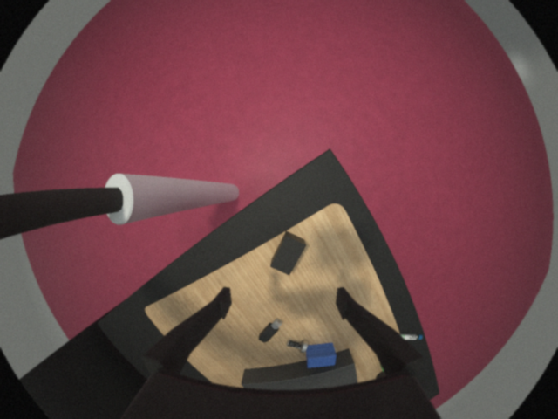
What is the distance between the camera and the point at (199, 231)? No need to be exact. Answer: 103 cm or so.
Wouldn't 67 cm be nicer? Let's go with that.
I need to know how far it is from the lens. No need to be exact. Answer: Maybe 103 cm.
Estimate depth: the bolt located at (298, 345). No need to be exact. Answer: Maybe 27 cm.
